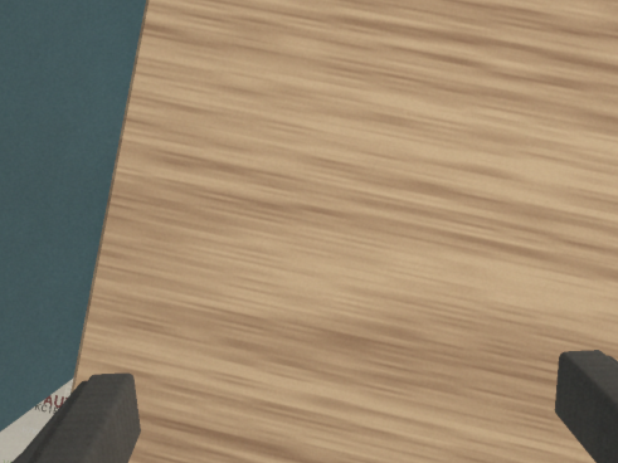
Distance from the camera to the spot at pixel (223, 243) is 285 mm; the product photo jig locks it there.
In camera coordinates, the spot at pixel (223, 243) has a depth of 285 mm.
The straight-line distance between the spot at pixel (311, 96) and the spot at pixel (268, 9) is 51 mm.
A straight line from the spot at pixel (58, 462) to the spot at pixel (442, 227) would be 215 mm long.
